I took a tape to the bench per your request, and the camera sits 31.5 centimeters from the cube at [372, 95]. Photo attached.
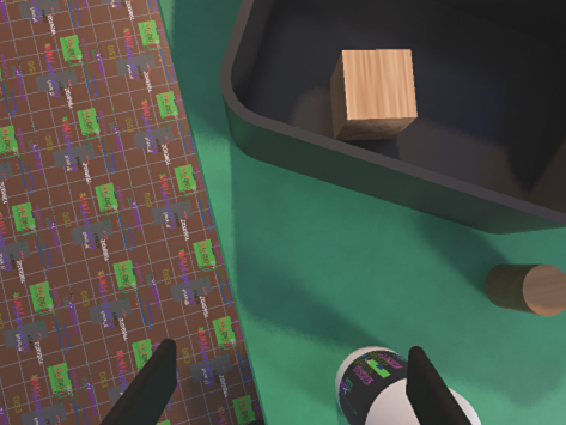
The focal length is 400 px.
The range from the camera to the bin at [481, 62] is 38.5 centimeters.
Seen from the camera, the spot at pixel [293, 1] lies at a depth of 38.1 centimeters.
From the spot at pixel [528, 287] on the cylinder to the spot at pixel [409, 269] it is 9.4 centimeters.
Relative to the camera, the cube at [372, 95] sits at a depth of 31.5 centimeters.
